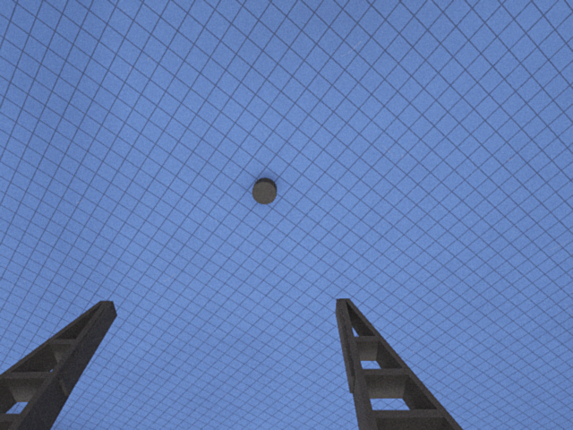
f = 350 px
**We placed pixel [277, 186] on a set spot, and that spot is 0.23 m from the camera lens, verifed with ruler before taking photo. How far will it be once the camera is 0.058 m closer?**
0.172 m

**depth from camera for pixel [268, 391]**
around 0.324 m

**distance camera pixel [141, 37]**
around 0.191 m

